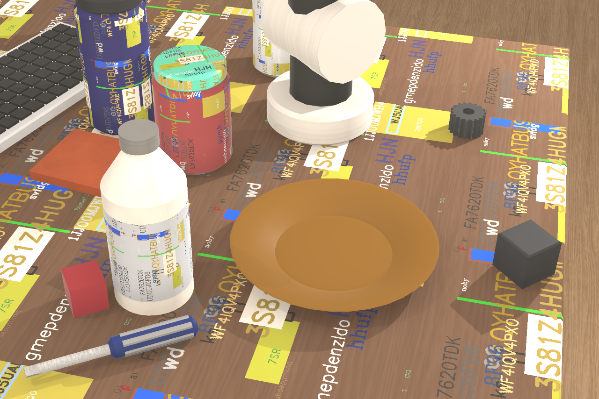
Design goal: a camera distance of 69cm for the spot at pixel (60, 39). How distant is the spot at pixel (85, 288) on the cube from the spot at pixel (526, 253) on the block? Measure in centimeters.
36.2 centimeters

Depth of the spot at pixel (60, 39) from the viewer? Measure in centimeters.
112.2 centimeters

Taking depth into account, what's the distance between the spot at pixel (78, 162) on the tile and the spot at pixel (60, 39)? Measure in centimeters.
25.1 centimeters

